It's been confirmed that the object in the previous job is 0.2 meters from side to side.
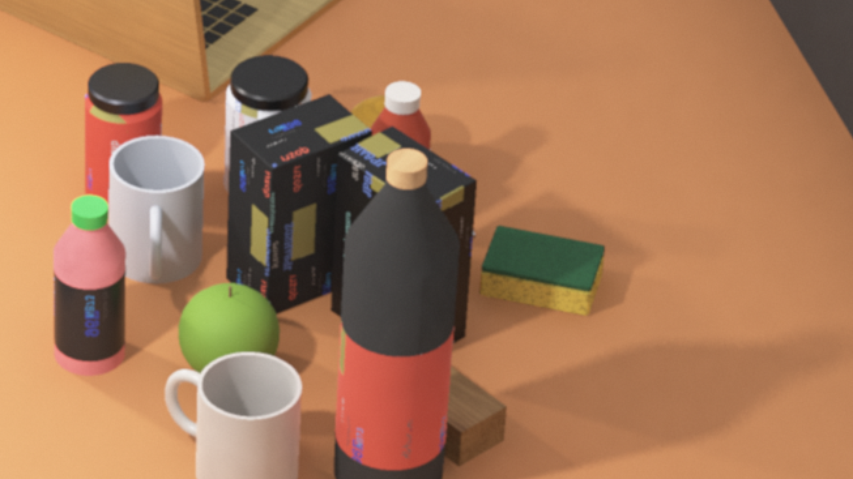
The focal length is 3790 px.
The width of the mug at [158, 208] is 0.08 meters.
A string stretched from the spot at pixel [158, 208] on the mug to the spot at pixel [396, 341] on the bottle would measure 0.34 meters.
